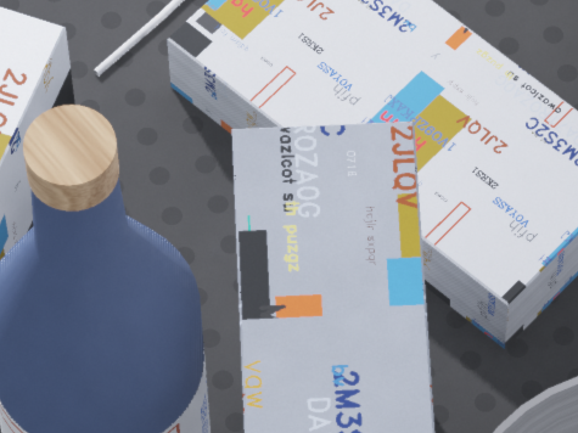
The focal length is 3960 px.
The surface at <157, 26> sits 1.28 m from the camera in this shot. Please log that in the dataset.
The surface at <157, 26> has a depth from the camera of 1.28 m.
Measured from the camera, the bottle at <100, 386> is 1.05 m away.
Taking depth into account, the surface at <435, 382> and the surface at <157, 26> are 0.16 m apart.
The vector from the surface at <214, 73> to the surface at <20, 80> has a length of 0.07 m.
